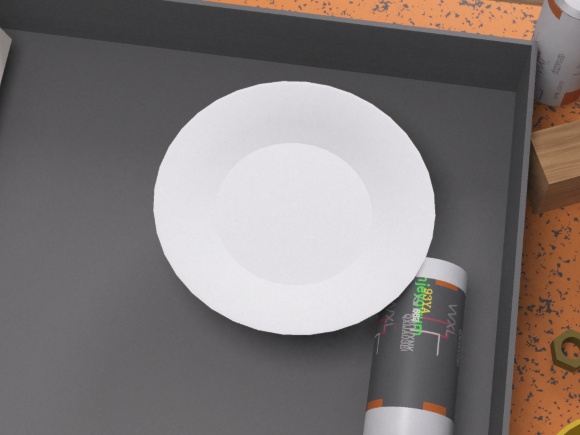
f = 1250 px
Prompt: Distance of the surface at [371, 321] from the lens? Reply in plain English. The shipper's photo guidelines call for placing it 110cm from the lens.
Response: The depth of the surface at [371, 321] is 91.3cm.

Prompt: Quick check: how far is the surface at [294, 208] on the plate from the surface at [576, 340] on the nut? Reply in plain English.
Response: The segment joining the surface at [294, 208] on the plate and the surface at [576, 340] on the nut has a length of 22.5cm.

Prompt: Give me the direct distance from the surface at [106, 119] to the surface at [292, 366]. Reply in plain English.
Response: A straight line from the surface at [106, 119] to the surface at [292, 366] would be 24.7cm long.

